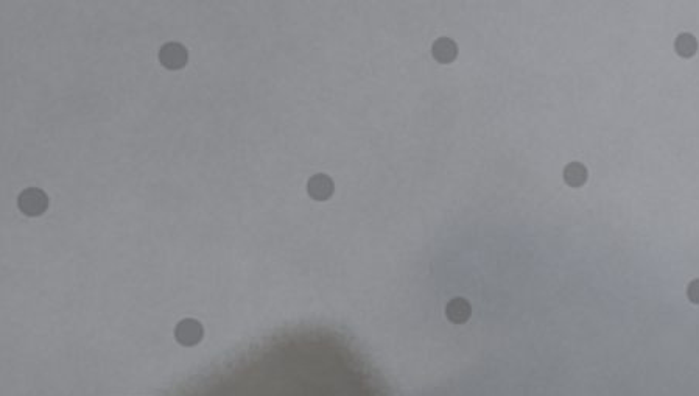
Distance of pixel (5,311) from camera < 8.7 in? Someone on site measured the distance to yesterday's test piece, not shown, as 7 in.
Yes
